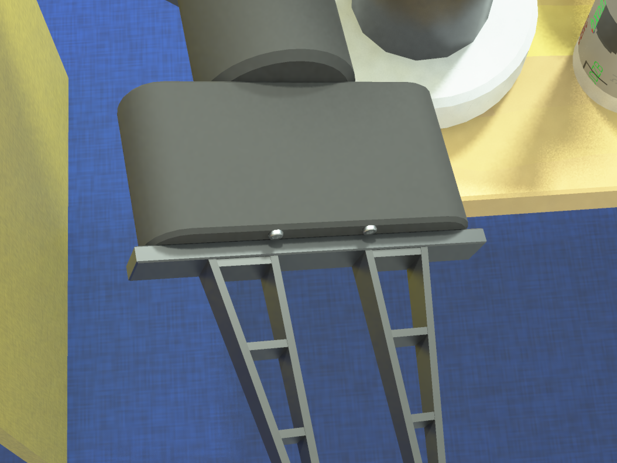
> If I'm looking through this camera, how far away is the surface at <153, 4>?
approx. 62.4 inches
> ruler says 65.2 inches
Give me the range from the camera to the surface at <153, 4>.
65.2 inches
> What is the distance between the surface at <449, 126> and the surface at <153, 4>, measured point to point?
approx. 42.2 inches
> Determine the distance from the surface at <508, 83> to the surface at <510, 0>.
approx. 1.9 inches
